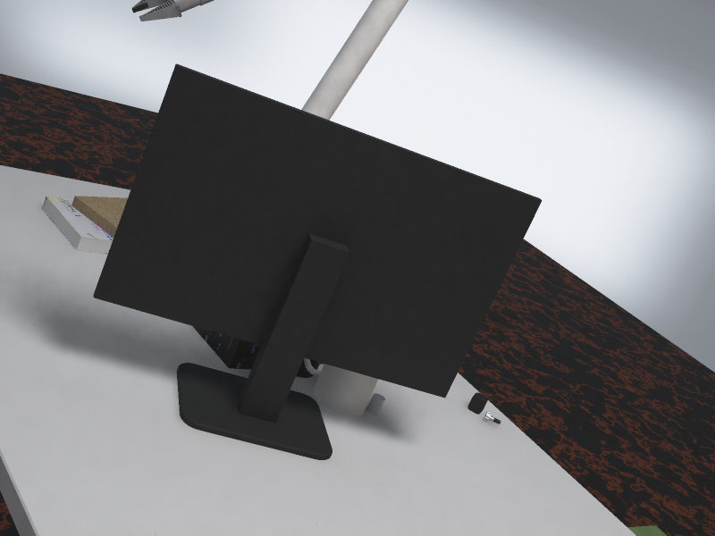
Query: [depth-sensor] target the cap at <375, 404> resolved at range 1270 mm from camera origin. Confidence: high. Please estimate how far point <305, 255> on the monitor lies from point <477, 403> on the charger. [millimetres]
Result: 460 mm
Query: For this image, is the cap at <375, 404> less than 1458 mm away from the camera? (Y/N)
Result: Y
